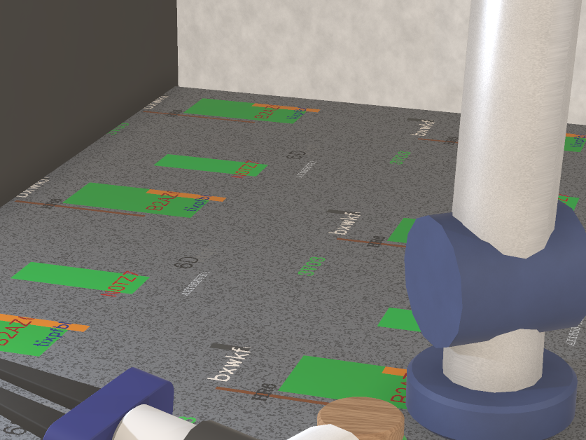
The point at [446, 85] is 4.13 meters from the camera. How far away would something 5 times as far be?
20.65 meters
